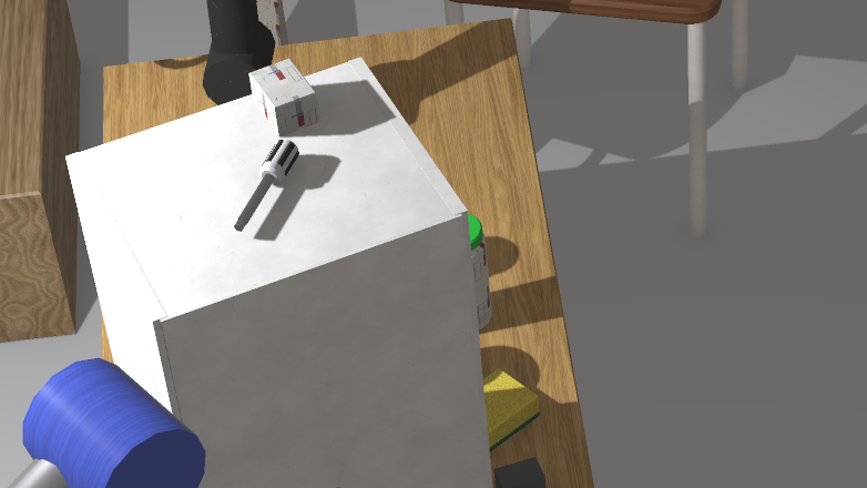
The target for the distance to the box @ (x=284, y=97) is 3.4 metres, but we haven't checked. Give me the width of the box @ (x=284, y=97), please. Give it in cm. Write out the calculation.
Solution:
Depth ≈ 245.9 cm
Edge pixels: (258, 107), (311, 87)
Size in pixels = √((311 - 258)² + (107 - 87)²) = 57 px
Focal length ≈ 2570 px
Actual size = depth × size in pixels / focal length = 245.9 × 57 / 2570 = 5.5 cm
